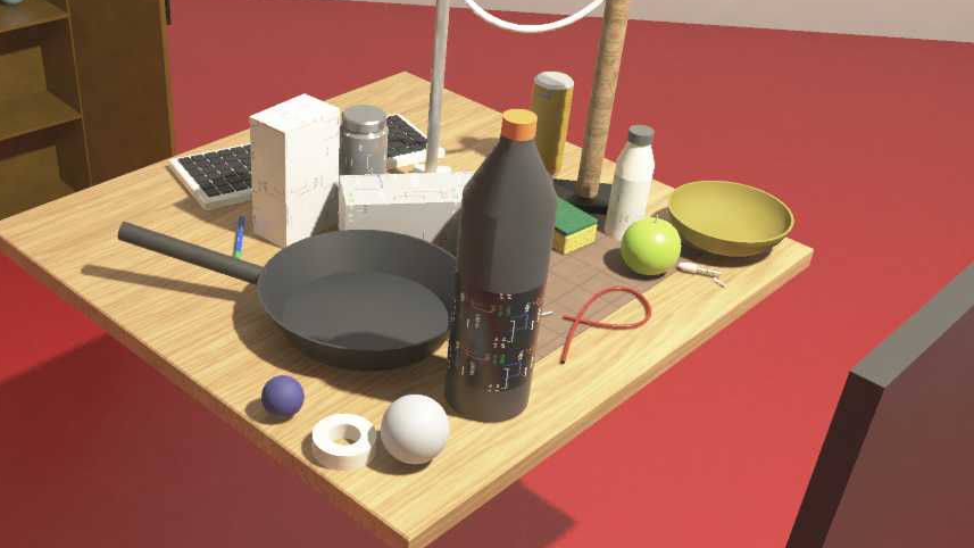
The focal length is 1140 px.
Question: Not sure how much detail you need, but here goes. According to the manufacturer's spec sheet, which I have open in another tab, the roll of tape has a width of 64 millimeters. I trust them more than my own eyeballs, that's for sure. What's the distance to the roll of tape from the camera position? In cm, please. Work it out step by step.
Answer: True size ≈ 6.4 cm (given)
Edge pixels: (313, 442), (375, 442)
Apparent size = 375 - 313 = 62 px
Distance from the camera = focal length × true size / apparent size = 1140 × 6.4 / 62 = 117.7 cm
